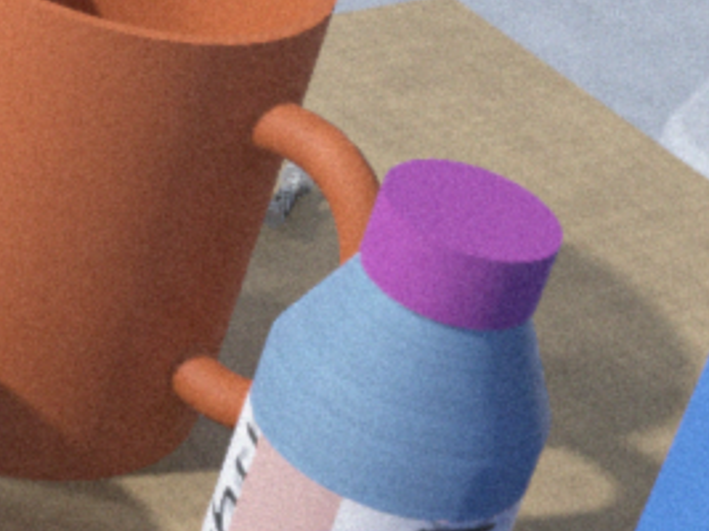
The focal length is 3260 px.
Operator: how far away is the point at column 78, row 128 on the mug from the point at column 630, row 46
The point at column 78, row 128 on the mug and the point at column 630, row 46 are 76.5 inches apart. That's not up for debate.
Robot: 76.5 inches
